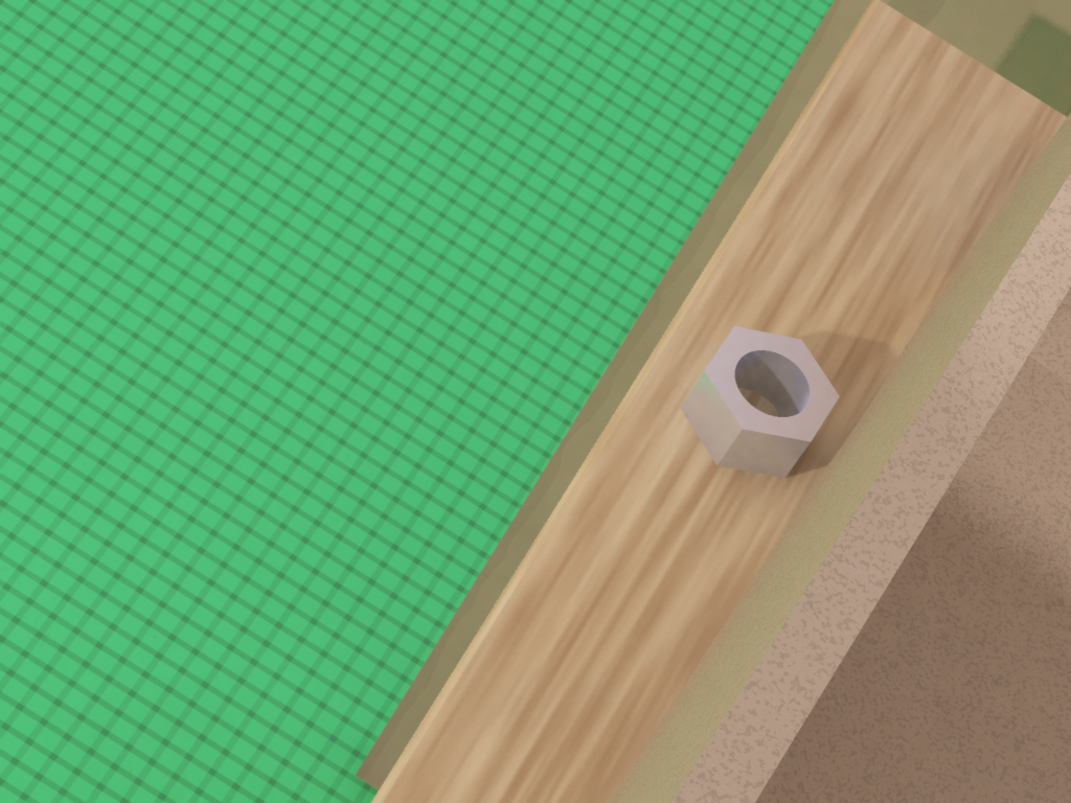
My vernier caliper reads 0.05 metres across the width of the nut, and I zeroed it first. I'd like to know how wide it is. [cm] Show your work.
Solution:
Physical size = 5.0 cm, as given
There's nothing to calculate: the width is 5.0 cm.
